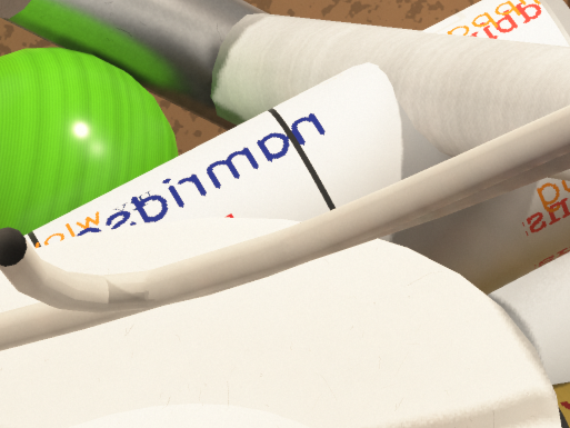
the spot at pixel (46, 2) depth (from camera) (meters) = 0.847
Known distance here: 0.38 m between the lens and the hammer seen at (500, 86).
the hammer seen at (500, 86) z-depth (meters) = 0.38
